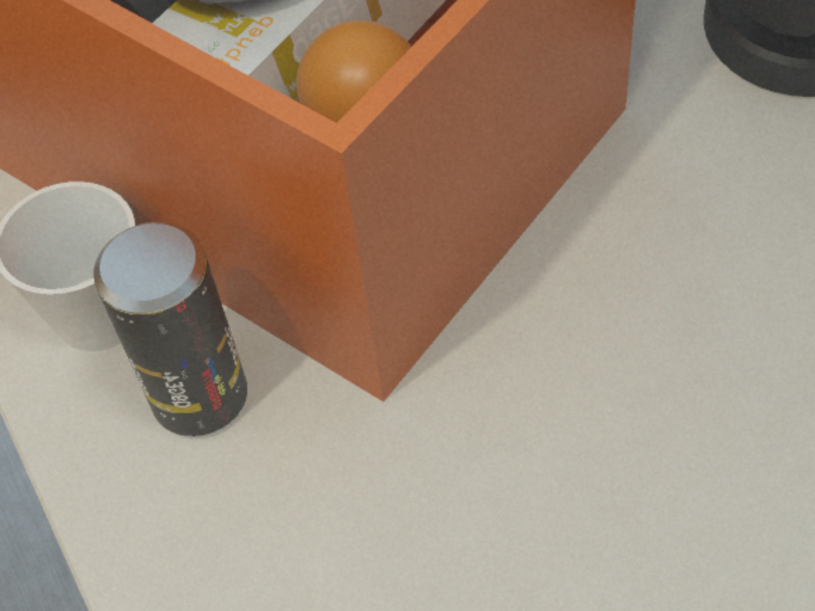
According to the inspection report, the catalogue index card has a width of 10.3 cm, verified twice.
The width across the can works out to 5.1 cm.
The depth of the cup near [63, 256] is 79.3 cm.
